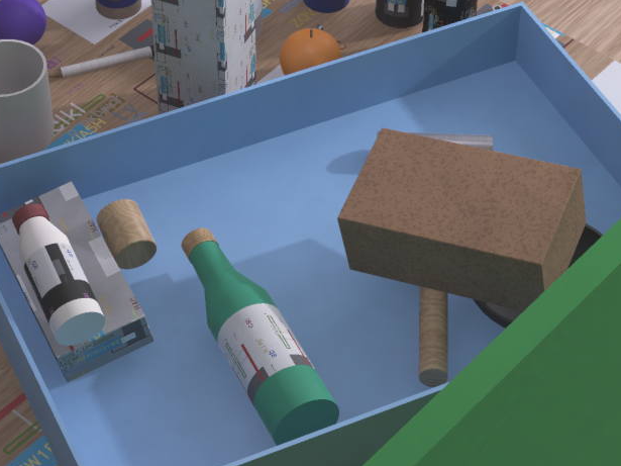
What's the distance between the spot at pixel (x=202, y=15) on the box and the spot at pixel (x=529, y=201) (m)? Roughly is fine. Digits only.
0.4
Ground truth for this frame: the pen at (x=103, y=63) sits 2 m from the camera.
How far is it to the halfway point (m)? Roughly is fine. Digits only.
1
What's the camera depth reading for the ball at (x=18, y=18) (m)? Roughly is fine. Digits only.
2
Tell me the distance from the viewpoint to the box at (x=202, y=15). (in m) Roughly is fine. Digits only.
1.8
